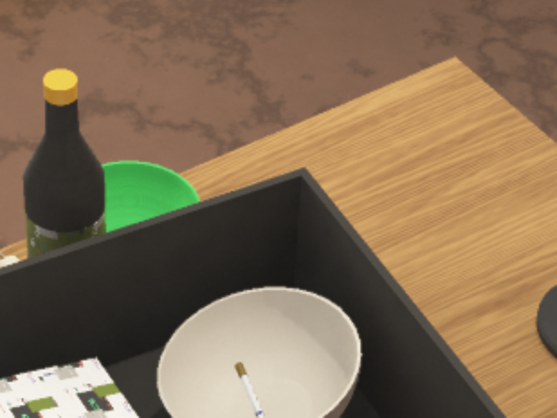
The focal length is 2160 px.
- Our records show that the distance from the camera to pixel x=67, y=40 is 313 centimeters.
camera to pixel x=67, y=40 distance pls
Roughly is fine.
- 313 centimeters
